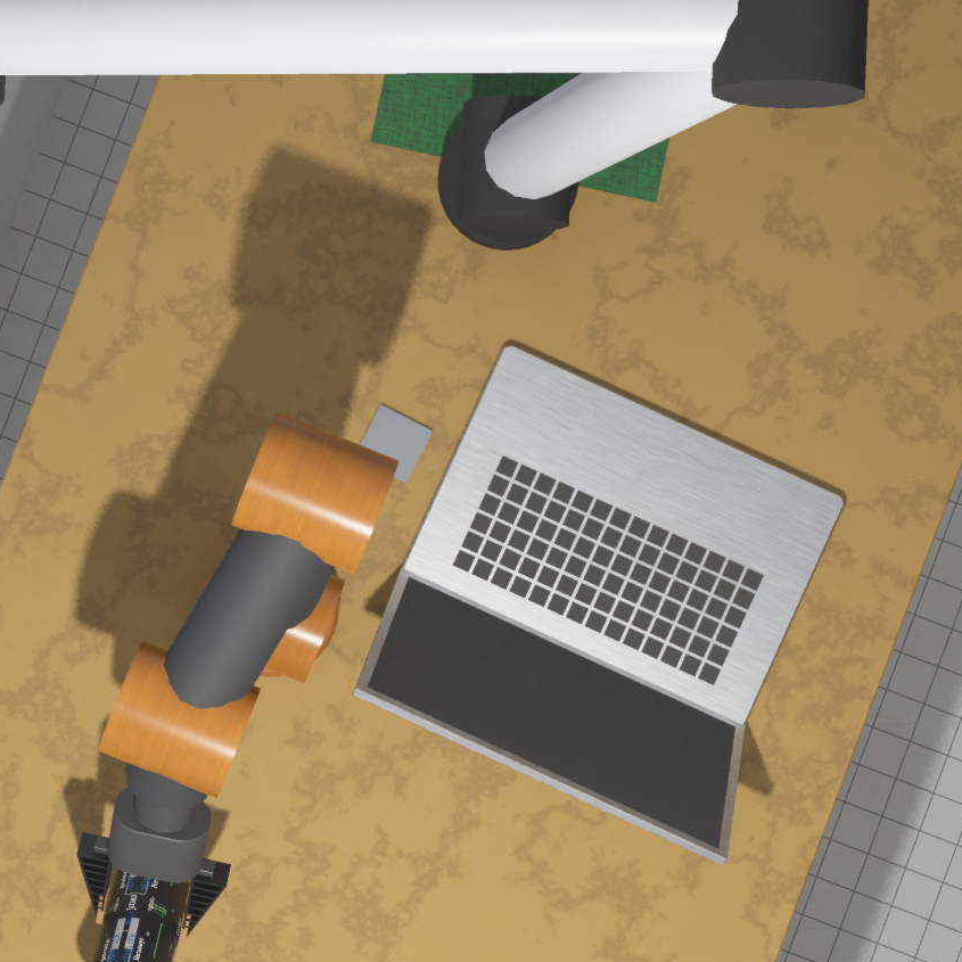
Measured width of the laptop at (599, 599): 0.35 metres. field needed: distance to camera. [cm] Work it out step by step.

Actual size ≈ 35.0 cm, as given
Endpoints: (424, 516), (768, 674)
Size in pixels = √((768 - 424)² + (674 - 516)²) = 379 px
Focal length ≈ 2610 px
Distance = focal length · actual size / size in pixels = 2610 · 35.0 / 379 = 241.0 cm
